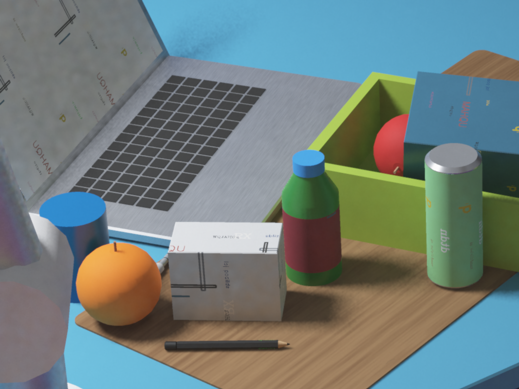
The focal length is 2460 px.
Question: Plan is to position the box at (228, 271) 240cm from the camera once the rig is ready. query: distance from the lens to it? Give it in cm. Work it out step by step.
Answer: Actual size ≈ 10.9 cm
Opposite edges: (169, 271), (285, 272)
Apparent size = √((285 − 169)² + (272 − 271)²) = 116 px
Distance = focal length × actual size ÷ apparent size = 2460 × 10.9 ÷ 116 = 231.2 cm
